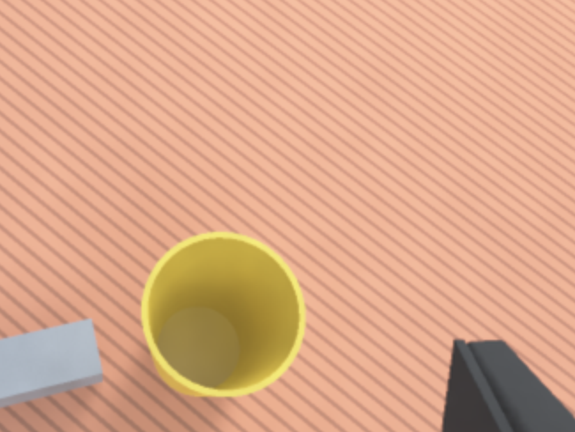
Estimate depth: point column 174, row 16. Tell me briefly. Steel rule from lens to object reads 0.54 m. It's 0.54 m away.
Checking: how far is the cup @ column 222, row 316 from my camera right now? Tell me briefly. 0.47 m from the camera.
